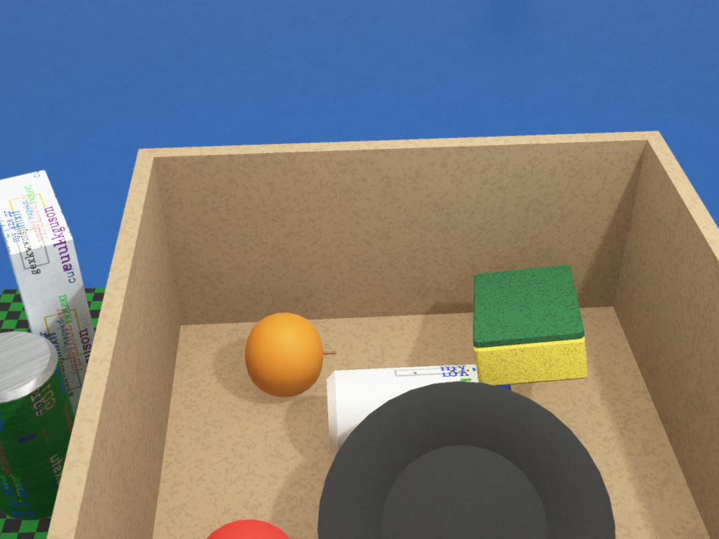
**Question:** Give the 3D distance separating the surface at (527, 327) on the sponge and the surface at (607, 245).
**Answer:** 175 mm

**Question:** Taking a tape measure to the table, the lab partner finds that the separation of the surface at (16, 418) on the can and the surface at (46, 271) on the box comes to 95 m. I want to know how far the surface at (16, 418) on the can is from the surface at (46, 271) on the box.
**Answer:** It looks closer to 95 mm, so I'd double-check that 95 m.

